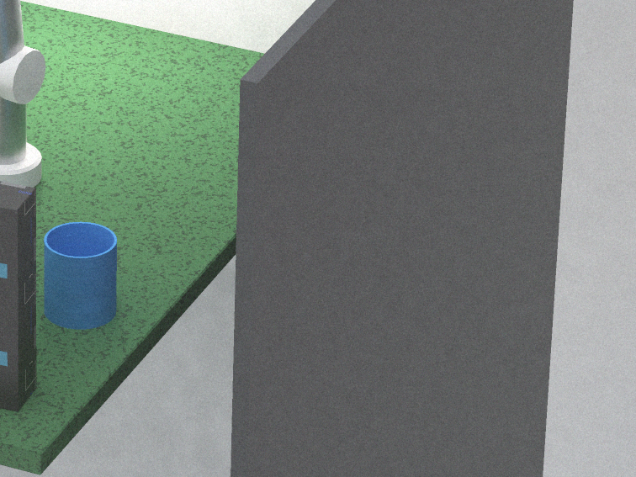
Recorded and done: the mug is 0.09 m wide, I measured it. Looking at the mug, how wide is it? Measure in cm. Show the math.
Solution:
Physical size ~ 9.0 cm (as stated)
So the width is 9.0 cm.
